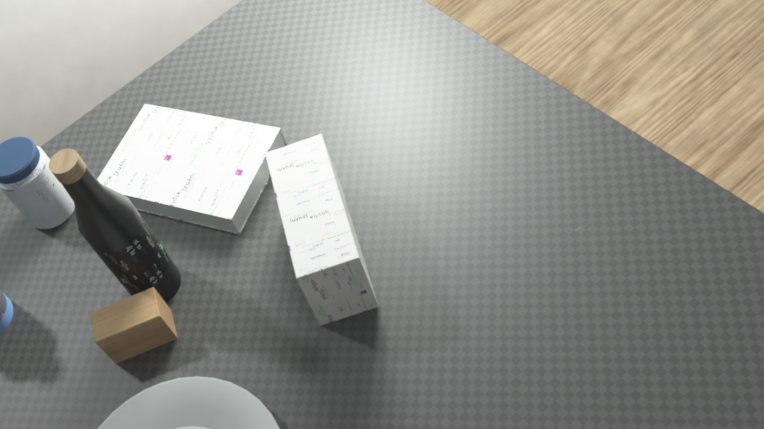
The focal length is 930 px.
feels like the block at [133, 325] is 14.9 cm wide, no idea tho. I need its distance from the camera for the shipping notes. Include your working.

Actual size ≈ 8.5 cm
Opposite edges: (95, 341), (171, 310)
Apparent size = sqrt((171 - 95)^2 + (341 - 310)^2) = 82 px
Distance from the camera = focal length * actual size / apparent size = 930 * 8.5 / 82 = 96.4 cm
